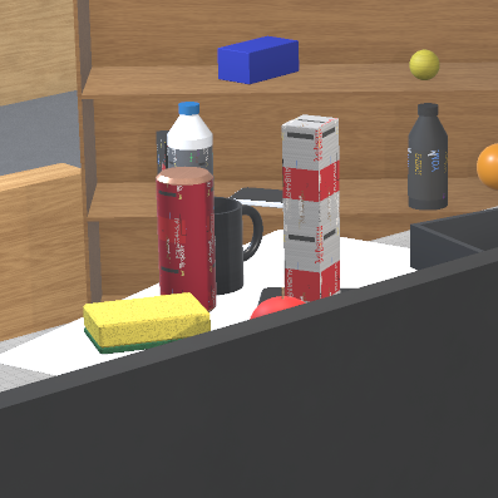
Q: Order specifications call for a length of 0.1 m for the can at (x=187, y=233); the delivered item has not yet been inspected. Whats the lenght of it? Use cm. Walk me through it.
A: Depth ≈ 201.9 cm
Edges: (183, 167), (188, 291)
Apparent span = sqrt((188 - 183)^2 + (291 - 167)^2) = 124 px
Focal length ≈ 2170 px
Physical span = depth * apparent span / focal length = 201.9 * 124 / 2170 = 11.5 cm
